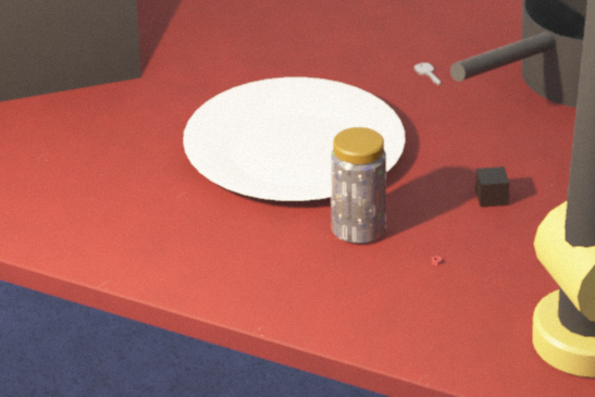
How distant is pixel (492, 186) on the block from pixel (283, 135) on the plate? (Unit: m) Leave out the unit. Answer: 0.28
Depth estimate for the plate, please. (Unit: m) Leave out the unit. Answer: 2.72
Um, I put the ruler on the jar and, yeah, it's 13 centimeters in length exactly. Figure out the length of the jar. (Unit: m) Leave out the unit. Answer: 0.13
